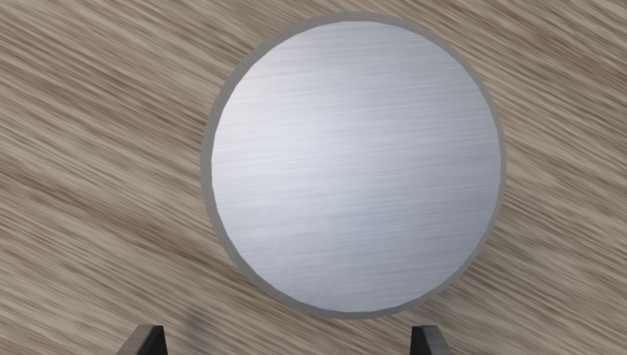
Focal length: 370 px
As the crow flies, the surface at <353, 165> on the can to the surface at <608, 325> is 126 mm.
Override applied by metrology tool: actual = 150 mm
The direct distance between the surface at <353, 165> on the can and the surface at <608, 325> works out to 150 mm.
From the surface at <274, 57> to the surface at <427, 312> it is 126 mm.
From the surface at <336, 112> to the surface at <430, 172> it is 35 mm.
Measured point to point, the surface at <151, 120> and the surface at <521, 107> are 158 mm apart.
